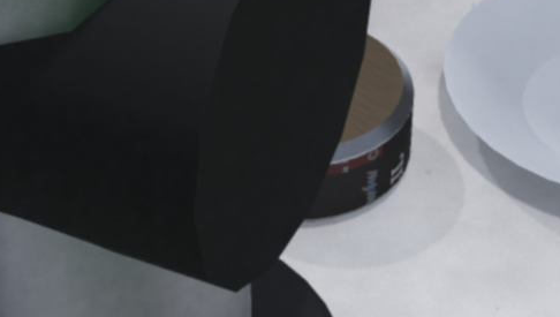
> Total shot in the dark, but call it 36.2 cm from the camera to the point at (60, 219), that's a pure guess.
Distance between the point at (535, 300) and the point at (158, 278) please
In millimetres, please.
roughly 187mm
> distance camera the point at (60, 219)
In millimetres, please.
roughly 401mm
